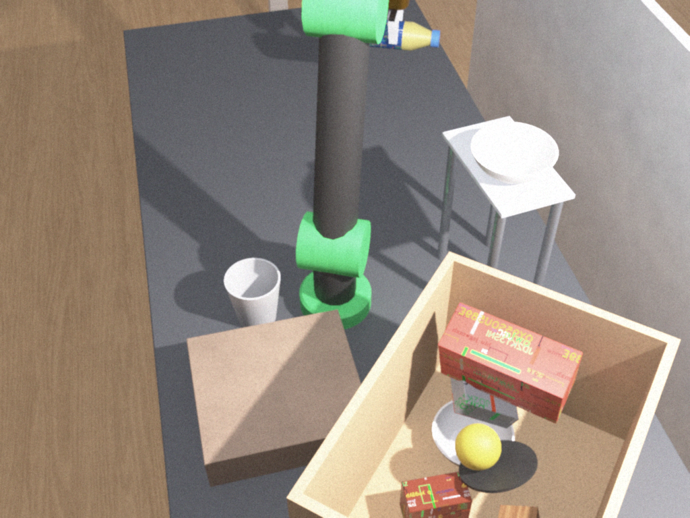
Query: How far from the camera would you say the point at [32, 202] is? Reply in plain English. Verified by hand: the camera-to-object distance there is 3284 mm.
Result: You said it's 3284 mm.
